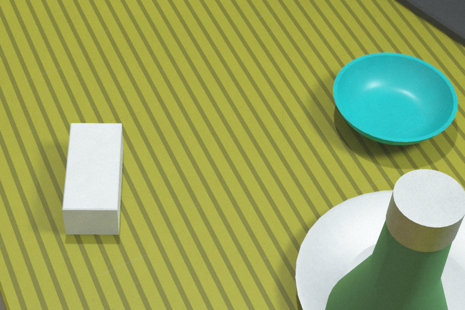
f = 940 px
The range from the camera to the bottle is 418 millimetres.
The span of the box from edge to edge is 38 millimetres.
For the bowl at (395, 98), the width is 92 millimetres.
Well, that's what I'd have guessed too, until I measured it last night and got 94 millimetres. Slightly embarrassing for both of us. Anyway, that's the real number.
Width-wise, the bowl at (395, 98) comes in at 94 millimetres.
